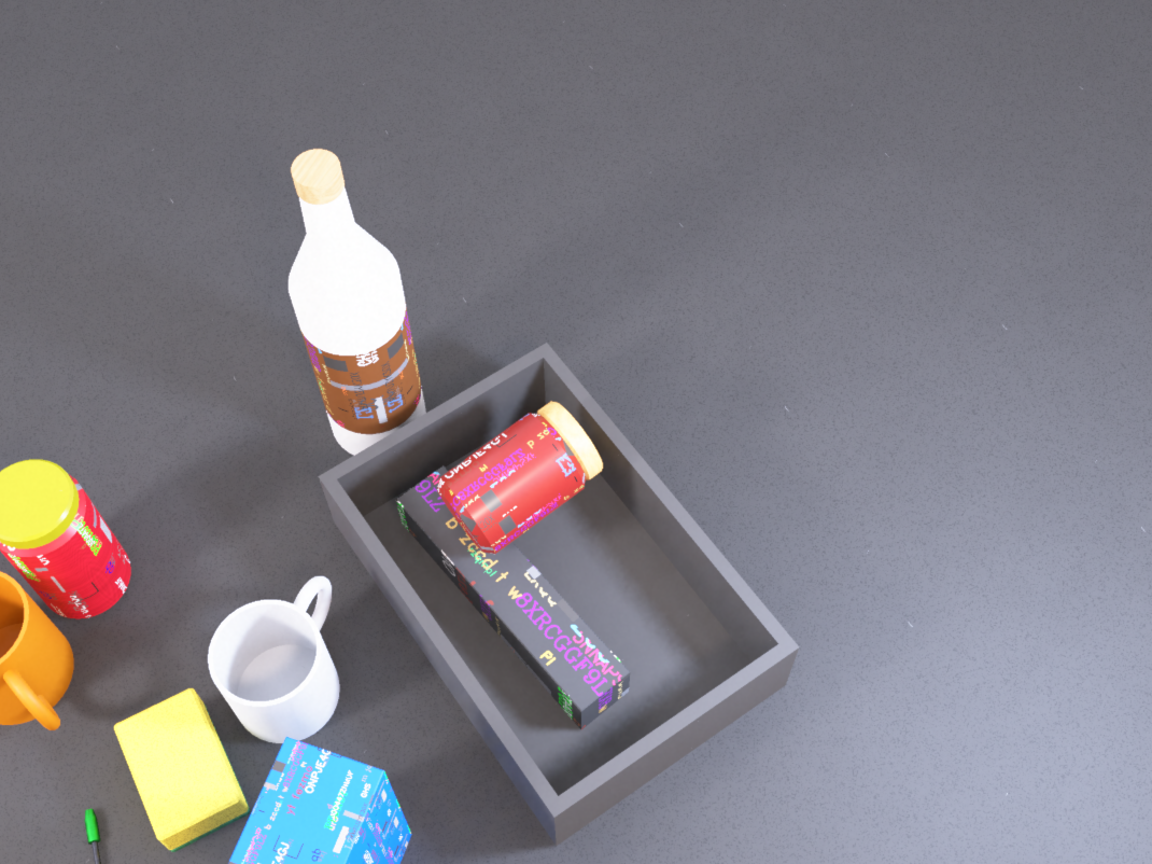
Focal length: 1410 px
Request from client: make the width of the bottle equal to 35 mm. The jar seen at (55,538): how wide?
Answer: around 65 mm
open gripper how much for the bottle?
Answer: around 73 mm
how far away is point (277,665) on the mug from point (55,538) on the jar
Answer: around 182 mm
